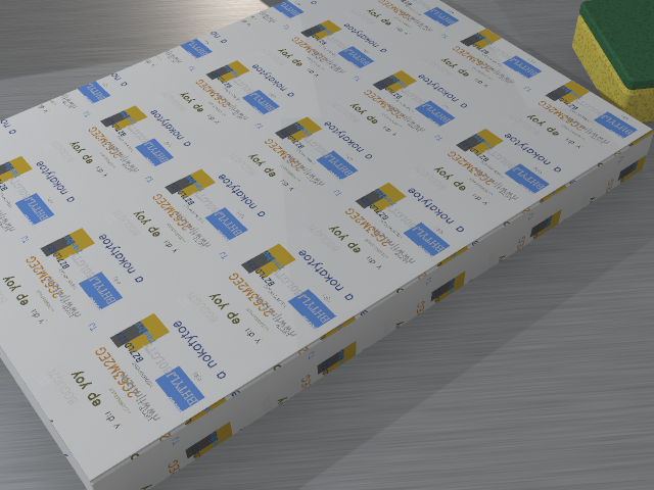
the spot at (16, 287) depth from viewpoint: 30.8 centimeters
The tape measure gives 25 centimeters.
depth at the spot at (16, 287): 25 centimeters
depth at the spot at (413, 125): 29.6 centimeters
